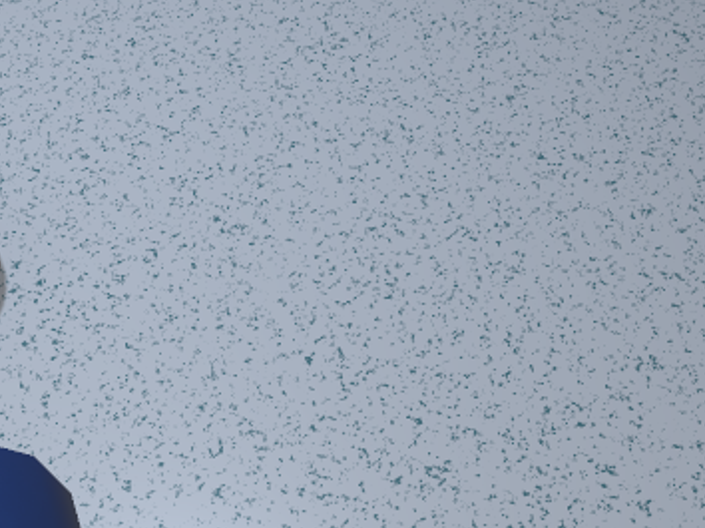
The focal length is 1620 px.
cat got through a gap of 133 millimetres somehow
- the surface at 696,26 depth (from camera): 857 millimetres.
